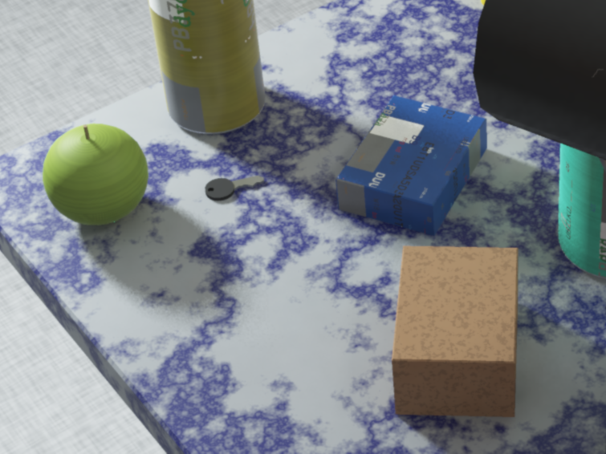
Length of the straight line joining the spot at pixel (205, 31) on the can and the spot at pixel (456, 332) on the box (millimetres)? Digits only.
271
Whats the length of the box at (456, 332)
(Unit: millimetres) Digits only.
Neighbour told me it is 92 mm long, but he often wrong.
97
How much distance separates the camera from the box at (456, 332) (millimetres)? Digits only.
925
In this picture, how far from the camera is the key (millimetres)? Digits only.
1082
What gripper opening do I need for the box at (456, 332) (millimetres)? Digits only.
66
